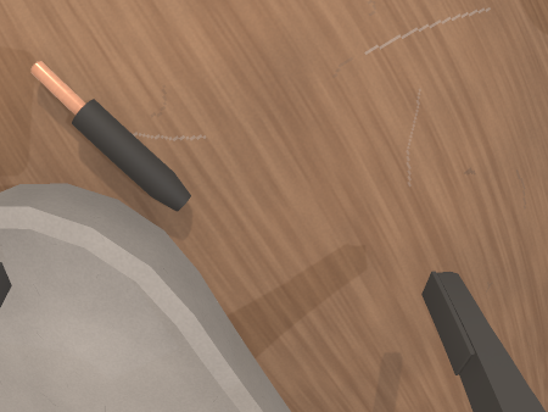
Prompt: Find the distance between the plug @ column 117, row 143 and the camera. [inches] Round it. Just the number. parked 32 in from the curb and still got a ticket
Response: 3

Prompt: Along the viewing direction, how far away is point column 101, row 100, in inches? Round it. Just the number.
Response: 4

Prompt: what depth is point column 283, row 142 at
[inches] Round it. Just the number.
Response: 4

